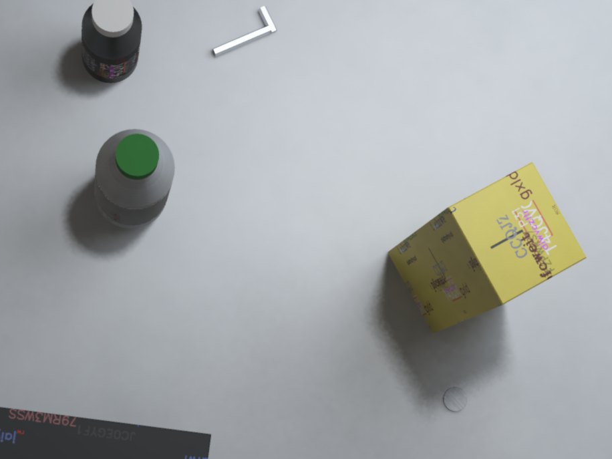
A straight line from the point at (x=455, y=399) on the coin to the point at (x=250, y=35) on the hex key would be 13.1 inches long.
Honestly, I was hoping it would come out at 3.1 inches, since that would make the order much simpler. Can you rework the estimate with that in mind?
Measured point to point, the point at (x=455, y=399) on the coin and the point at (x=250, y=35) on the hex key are 13.1 inches apart.
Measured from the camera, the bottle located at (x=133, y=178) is 39.6 inches away.
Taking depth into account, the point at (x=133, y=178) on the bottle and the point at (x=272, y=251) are 6.9 inches apart.
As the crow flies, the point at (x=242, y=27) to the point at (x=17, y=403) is 13.7 inches.
